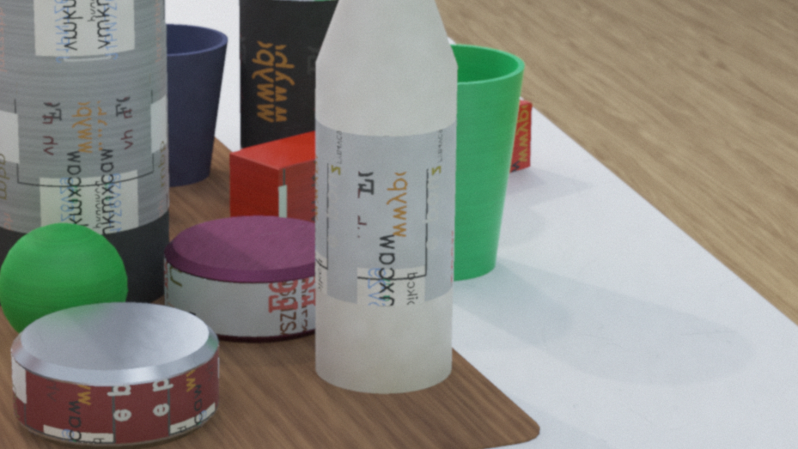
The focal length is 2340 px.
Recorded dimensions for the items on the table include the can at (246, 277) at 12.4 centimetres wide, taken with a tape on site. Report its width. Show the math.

True size = 12.4 cm (your figure)
So the width is 12.4 cm.
